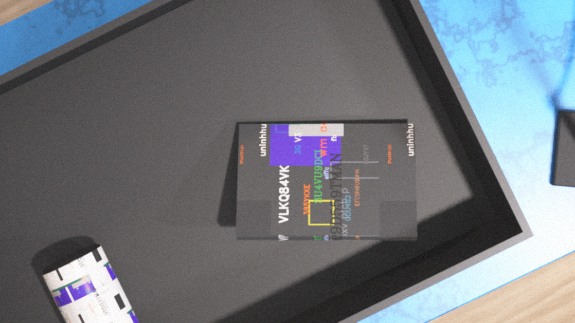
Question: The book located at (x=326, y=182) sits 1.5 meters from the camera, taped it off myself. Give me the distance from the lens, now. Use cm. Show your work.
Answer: Depth = 150.0 cm (from the question)
Answer: 150.0 cm
